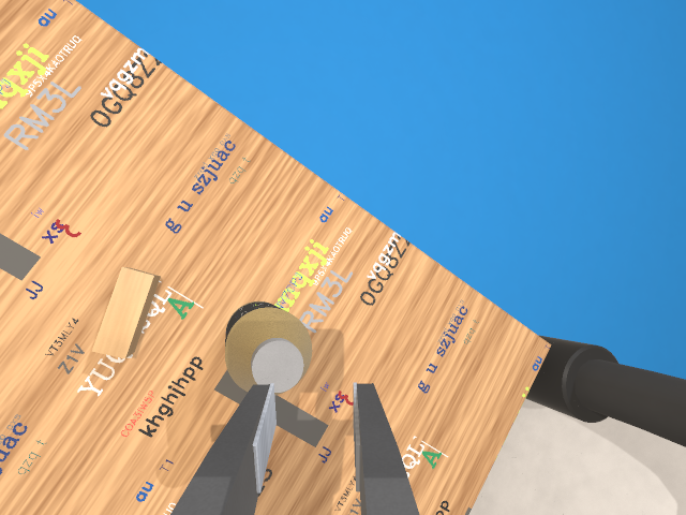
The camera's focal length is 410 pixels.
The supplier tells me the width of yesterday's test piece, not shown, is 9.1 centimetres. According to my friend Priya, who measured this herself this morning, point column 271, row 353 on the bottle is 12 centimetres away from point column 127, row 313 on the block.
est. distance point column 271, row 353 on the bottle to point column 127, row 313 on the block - 12 centimetres
